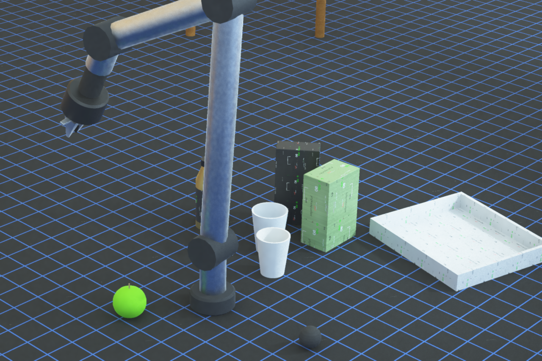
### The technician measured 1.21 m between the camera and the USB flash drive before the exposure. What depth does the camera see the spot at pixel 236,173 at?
The distance between the lens and the spot at pixel 236,173 is 2.92 m.

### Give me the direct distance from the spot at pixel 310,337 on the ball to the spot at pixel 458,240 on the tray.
Taking depth into account, the spot at pixel 310,337 on the ball and the spot at pixel 458,240 on the tray are 0.53 m apart.

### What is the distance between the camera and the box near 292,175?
Seen from the camera, the box near 292,175 lies at a depth of 2.65 m.

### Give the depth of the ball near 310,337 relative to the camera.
Along the camera's viewing axis, the ball near 310,337 is 2.25 m out.

